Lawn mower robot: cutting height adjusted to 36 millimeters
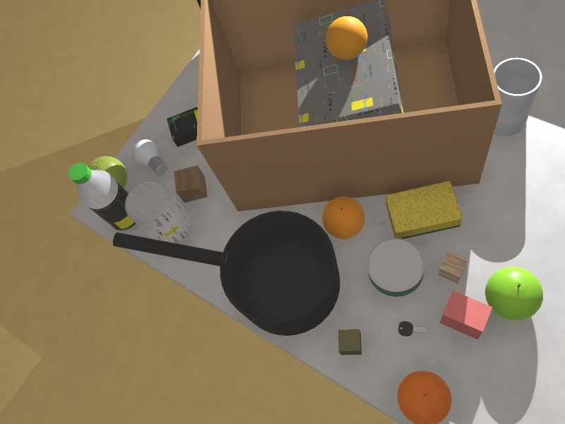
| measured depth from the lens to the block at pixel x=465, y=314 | 767 millimeters |
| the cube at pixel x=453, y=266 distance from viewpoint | 819 millimeters |
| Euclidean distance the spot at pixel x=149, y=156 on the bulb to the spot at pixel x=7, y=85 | 1378 millimeters |
